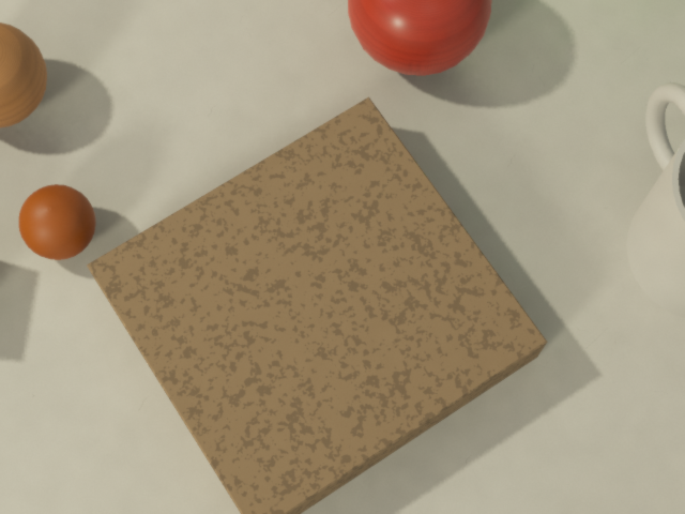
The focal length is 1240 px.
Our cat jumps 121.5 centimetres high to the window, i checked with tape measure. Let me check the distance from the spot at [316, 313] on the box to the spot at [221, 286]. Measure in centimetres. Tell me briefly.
About 5 centimetres.
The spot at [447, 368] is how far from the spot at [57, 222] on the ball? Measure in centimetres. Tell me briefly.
My estimate is 21.2 centimetres.
